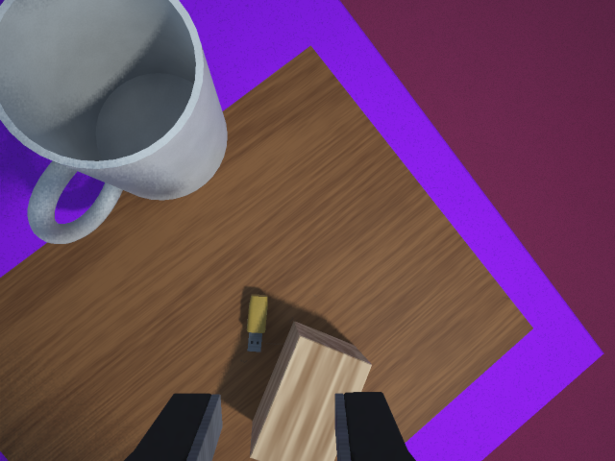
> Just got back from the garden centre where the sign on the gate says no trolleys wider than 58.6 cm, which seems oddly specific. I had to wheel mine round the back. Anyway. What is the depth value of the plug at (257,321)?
26.3 cm.
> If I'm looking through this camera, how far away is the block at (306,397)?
22.9 cm.
